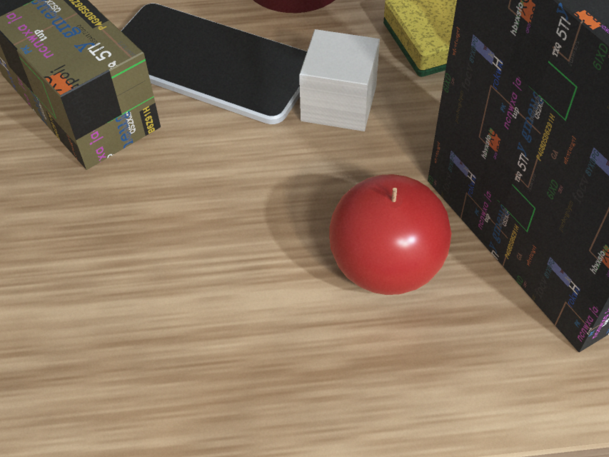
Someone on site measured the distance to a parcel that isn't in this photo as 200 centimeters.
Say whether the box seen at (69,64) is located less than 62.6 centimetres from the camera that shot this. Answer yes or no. yes
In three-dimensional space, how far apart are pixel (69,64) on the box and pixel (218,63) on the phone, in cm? It comes to 12.8 centimetres.
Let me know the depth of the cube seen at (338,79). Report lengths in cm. 56.5 centimetres or so.
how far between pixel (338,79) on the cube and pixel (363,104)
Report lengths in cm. 2.7 centimetres
